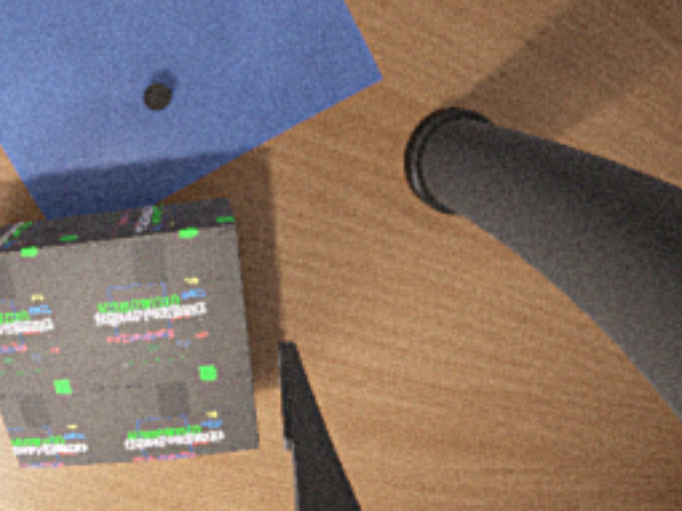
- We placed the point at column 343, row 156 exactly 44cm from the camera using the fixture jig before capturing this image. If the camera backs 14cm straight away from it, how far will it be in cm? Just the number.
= 58
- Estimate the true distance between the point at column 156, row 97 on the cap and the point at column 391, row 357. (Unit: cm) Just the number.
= 31.1
